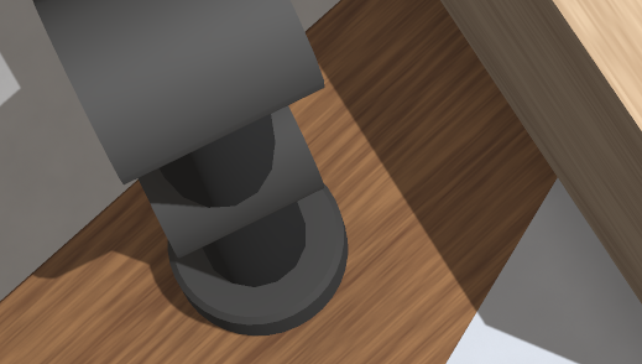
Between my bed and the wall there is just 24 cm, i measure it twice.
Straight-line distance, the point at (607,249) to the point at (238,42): 63 cm.
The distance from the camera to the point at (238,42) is 101 cm.
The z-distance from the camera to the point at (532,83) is 153 cm.
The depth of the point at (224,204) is 141 cm.
